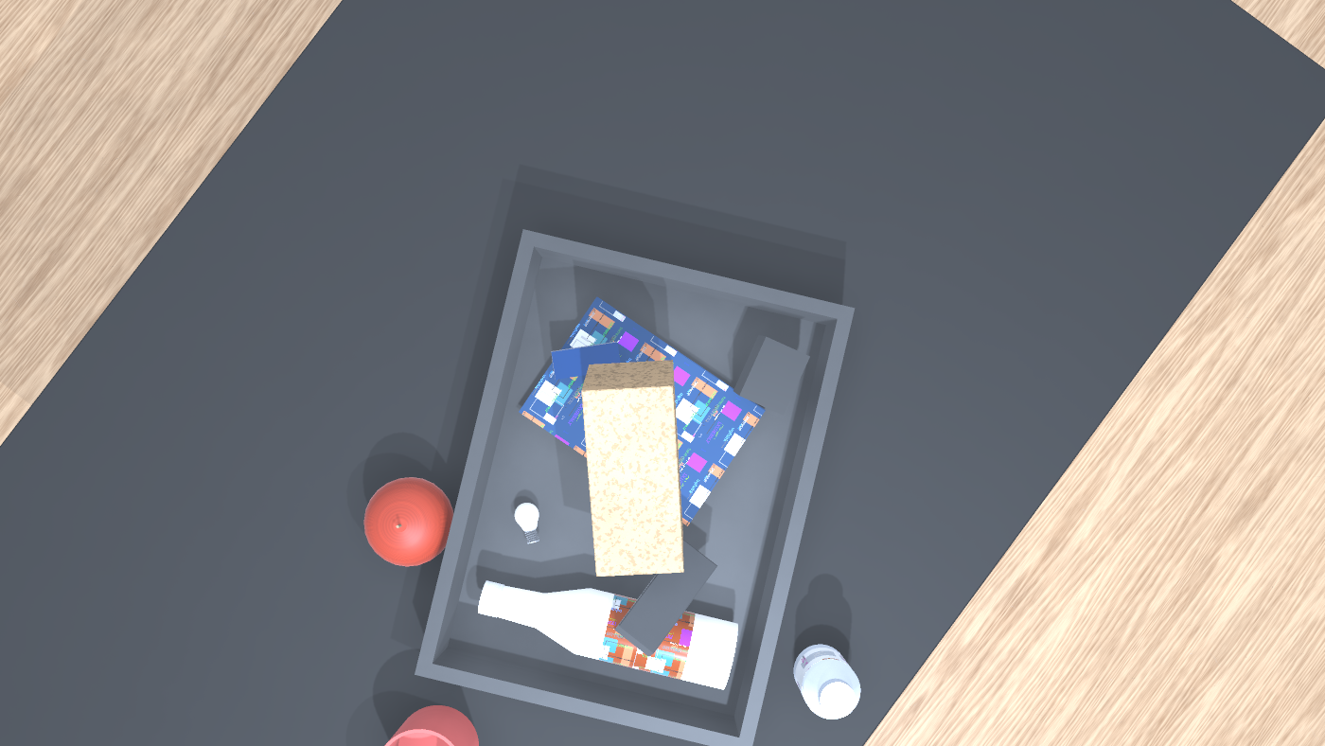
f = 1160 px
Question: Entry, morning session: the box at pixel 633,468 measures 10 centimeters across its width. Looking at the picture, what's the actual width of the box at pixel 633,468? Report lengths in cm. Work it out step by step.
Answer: Actual size ~ 10.0 cm (as stated)
Answer: 10.0 cm
